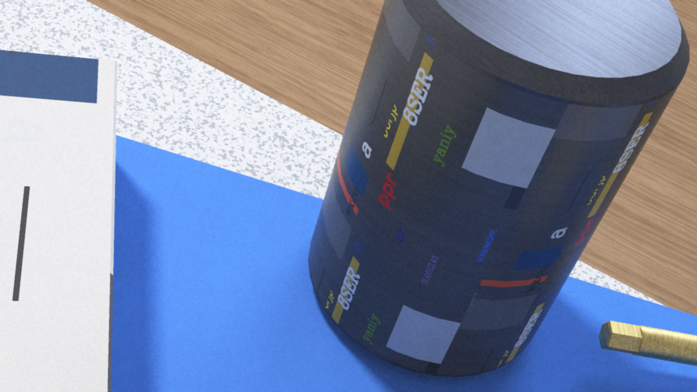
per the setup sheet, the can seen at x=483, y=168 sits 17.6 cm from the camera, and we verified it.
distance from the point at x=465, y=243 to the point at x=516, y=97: 3.4 cm
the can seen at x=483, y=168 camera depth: 17.6 cm
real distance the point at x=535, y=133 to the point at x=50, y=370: 8.7 cm
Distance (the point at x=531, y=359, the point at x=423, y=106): 7.9 cm
